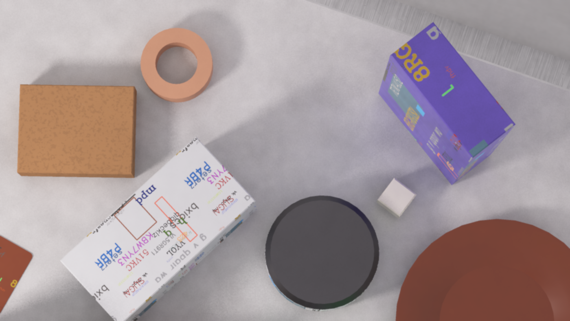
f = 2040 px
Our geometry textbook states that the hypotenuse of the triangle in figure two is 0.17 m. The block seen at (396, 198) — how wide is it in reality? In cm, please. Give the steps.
Depth: about 153.3 cm
Edges: (385, 190), (407, 206)
Size in pixels = sqrt((407 - 385)^2 + (206 - 190)^2) = 27 px
Real size = depth * size in pixels / focal length = 153.3 * 27 / 2040 = 2.0 cm
